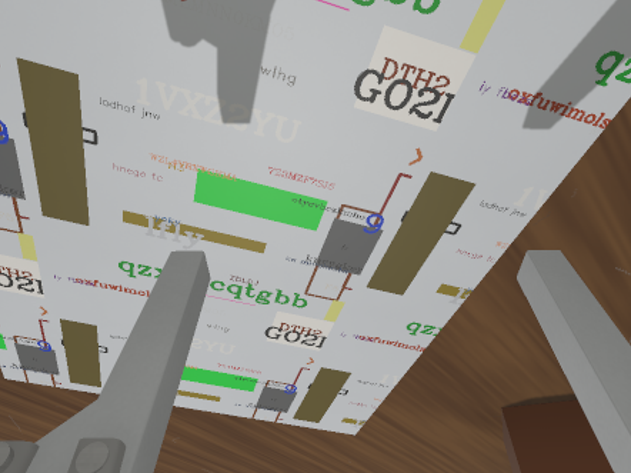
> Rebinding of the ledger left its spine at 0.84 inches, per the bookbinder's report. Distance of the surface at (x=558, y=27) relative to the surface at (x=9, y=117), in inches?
about 6 inches
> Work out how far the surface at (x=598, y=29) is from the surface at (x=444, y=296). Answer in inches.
about 4 inches
